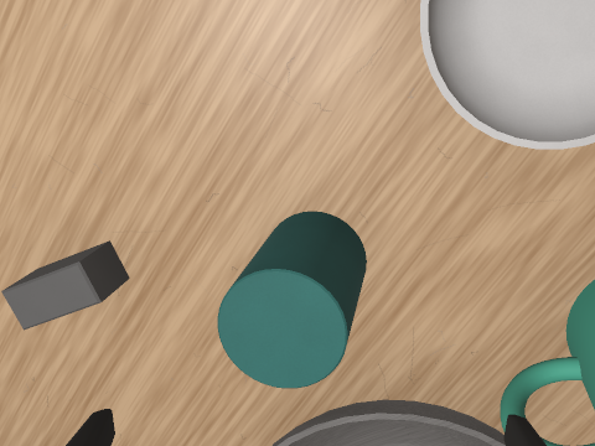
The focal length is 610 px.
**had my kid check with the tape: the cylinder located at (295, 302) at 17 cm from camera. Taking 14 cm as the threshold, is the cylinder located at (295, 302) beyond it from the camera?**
yes

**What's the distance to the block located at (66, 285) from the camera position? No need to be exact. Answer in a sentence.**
The depth at the block located at (66, 285) is 22 cm.

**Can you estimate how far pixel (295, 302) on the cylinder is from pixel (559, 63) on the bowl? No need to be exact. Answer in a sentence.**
Pixel (559, 63) on the bowl and pixel (295, 302) on the cylinder are 11 cm apart.

